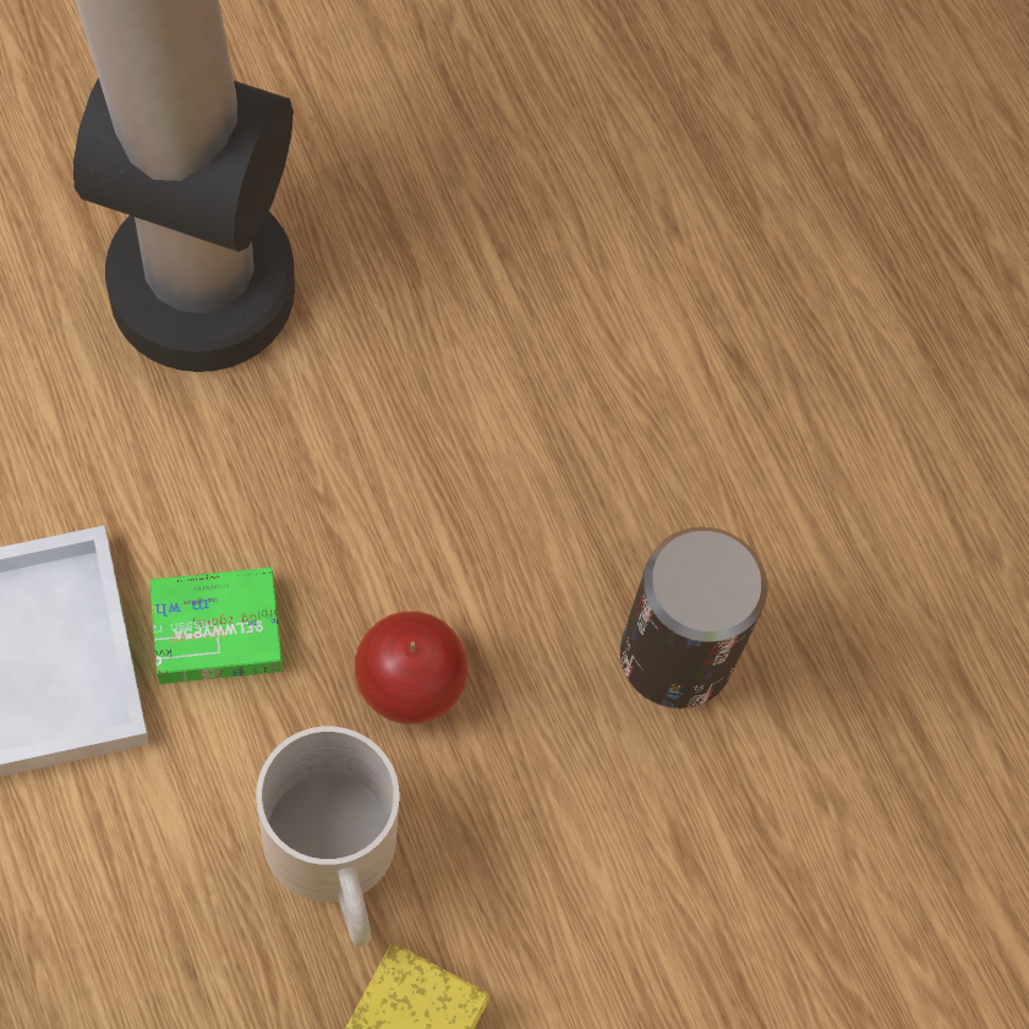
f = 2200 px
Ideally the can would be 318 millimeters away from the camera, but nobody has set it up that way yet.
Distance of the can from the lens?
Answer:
~1167 millimeters
